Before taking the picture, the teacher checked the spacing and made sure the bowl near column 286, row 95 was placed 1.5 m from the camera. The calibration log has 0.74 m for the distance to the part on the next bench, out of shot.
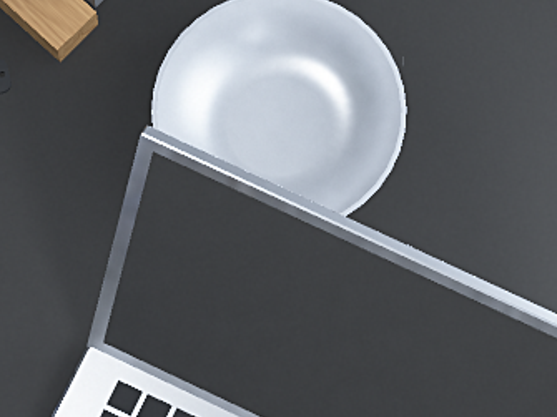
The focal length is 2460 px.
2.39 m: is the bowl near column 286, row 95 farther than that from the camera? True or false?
False.

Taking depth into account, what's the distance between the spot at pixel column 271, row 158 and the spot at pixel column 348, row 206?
I get 0.07 m.

